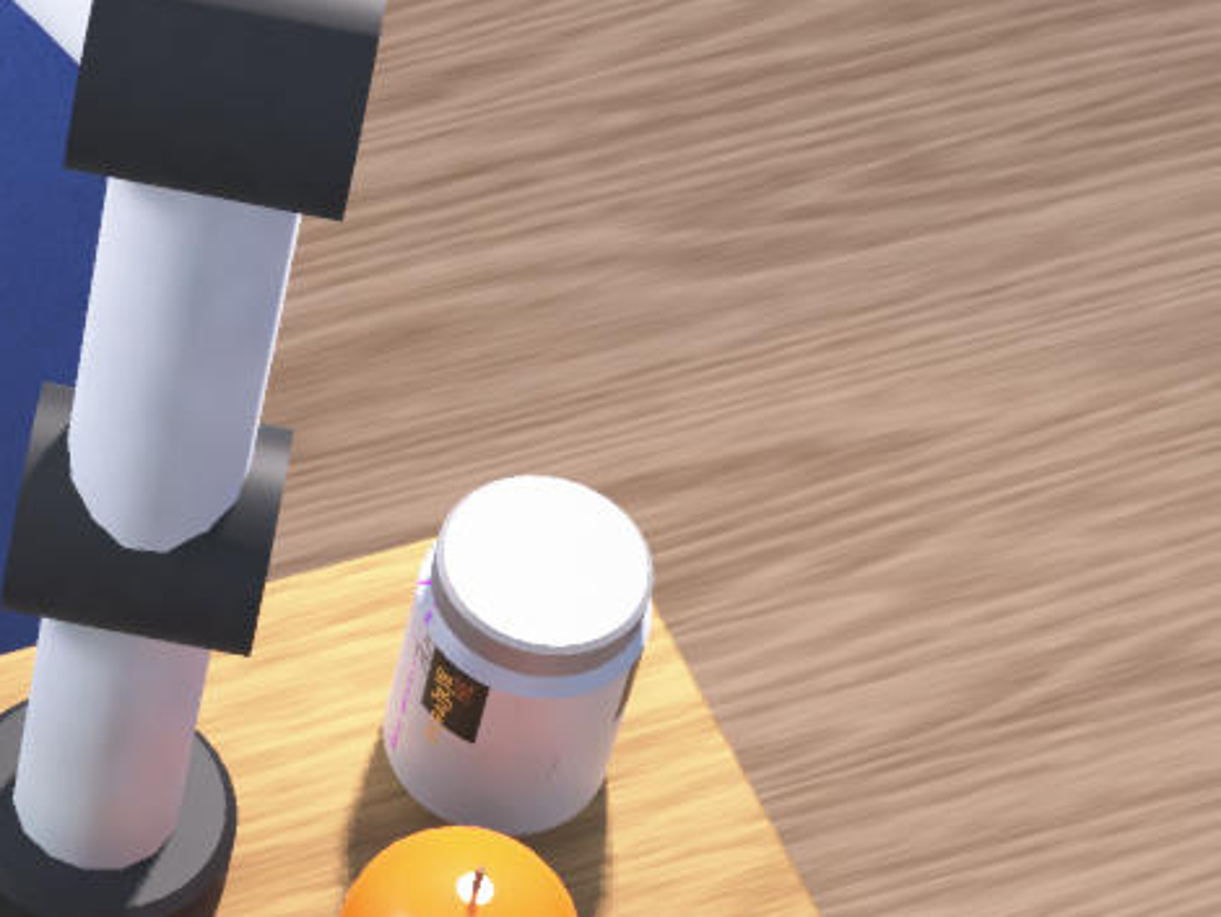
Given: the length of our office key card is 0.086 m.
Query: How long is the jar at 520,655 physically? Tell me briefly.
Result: The overall length of the jar at 520,655 works out to 0.11 m.
